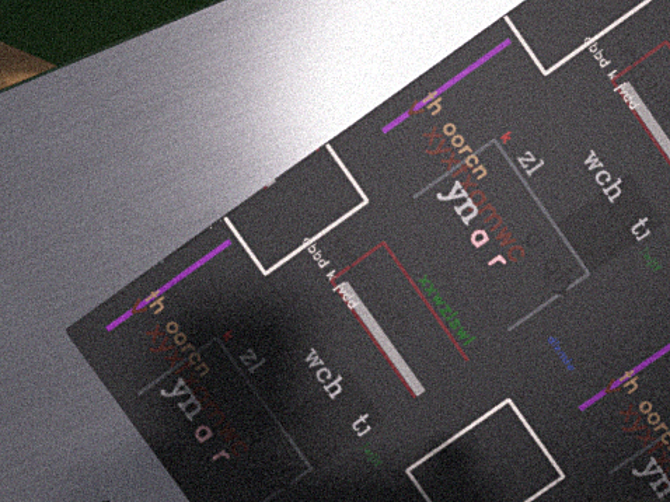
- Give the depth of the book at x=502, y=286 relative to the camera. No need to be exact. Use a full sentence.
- The z-distance from the camera to the book at x=502, y=286 is 21 centimetres.
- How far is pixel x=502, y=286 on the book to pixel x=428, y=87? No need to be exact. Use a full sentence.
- Going straight from pixel x=502, y=286 on the book to pixel x=428, y=87 covers 7 centimetres.
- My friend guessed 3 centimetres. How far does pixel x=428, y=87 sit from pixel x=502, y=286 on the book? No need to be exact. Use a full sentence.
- The 3D distance between pixel x=502, y=286 on the book and pixel x=428, y=87 comes to 7 centimetres.
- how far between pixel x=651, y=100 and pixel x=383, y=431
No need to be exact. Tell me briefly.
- The distance from pixel x=651, y=100 to pixel x=383, y=431 is 13 centimetres.
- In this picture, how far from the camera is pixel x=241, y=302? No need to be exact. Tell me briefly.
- The scene depth at pixel x=241, y=302 is 22 centimetres.
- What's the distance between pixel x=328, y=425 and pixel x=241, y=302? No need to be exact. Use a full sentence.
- Taking depth into account, pixel x=328, y=425 and pixel x=241, y=302 are 5 centimetres apart.
